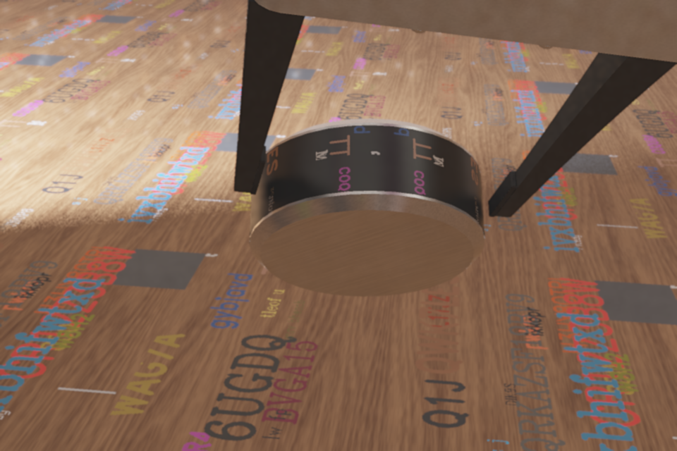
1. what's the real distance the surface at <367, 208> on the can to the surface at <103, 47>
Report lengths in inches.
46.4 inches.
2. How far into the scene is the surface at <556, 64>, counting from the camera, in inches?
57.4 inches.
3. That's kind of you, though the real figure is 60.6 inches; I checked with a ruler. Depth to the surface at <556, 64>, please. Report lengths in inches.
60.6 inches.
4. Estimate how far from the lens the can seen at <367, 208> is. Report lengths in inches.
14.9 inches.
